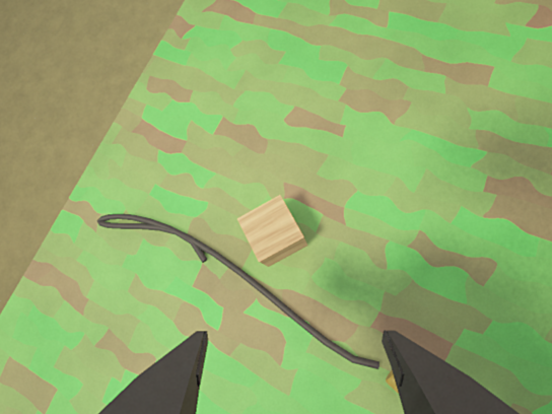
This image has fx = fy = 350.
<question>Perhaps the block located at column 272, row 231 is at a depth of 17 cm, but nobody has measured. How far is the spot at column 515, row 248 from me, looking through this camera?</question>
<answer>around 24 cm</answer>
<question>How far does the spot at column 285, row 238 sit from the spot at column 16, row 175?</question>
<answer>around 145 cm</answer>
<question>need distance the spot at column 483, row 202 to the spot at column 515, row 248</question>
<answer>around 4 cm</answer>
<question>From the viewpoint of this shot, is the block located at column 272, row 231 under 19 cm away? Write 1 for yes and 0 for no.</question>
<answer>0</answer>
